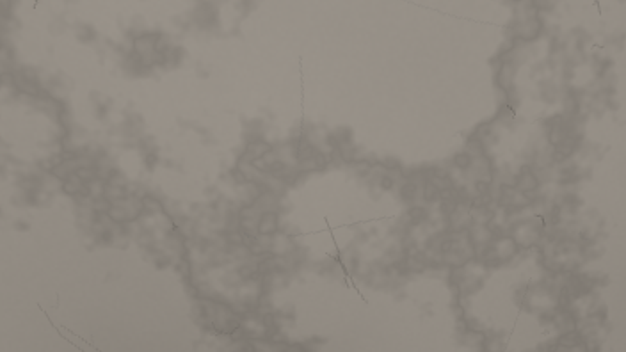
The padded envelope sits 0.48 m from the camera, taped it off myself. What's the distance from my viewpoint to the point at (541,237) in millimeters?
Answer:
~109 millimeters
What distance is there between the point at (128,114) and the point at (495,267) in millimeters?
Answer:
~61 millimeters
